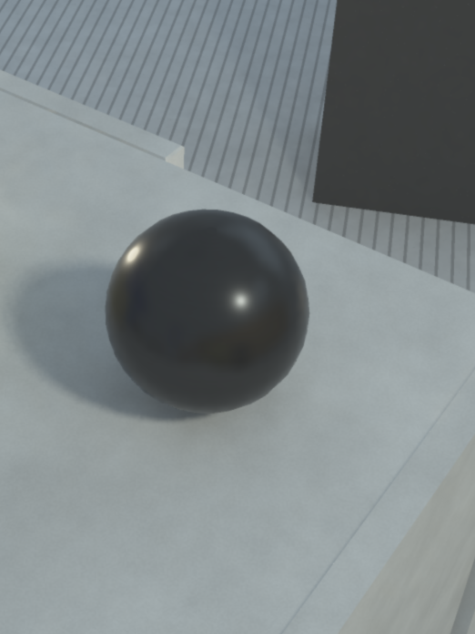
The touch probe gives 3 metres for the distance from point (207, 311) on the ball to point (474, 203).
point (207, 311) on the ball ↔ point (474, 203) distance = 3 metres
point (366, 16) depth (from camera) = 3.021 metres
